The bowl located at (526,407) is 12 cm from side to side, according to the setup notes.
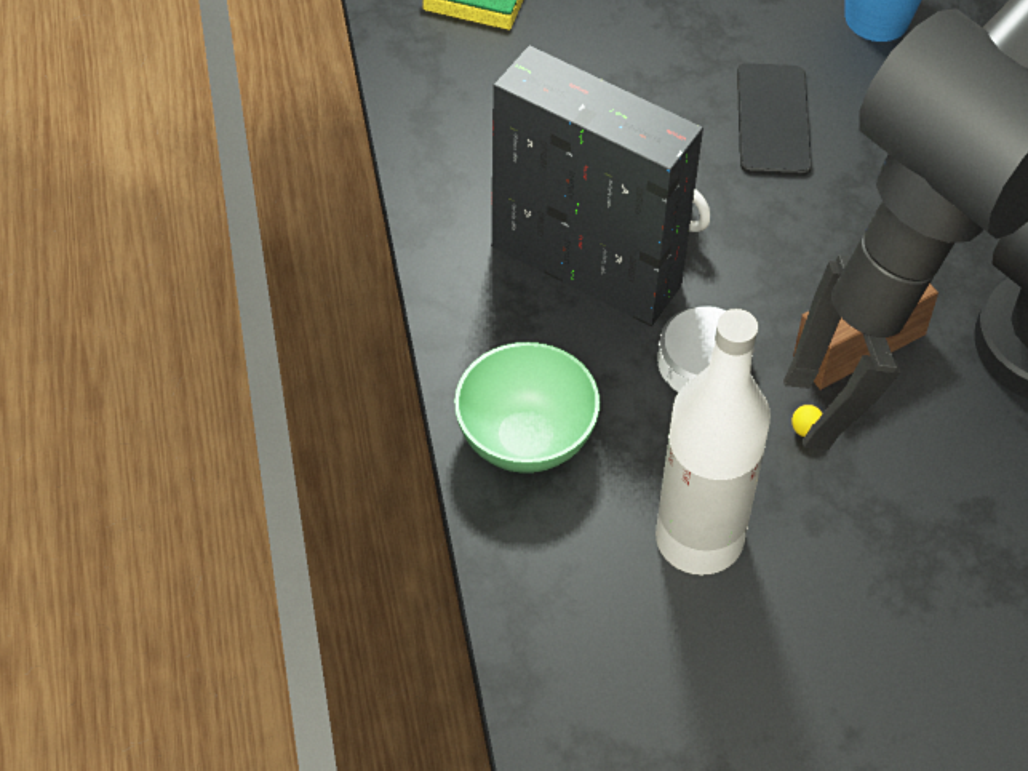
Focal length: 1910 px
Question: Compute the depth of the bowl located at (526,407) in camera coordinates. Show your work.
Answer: Real size = 12.0 cm (your figure)
Edge pixels: (478, 453), (573, 358)
Apparent size = √((573 - 478)² + (453 - 358)²) = 134 px
Depth = focal length · real size / apparent size = 1910 · 12.0 / 134 = 171.0 cm
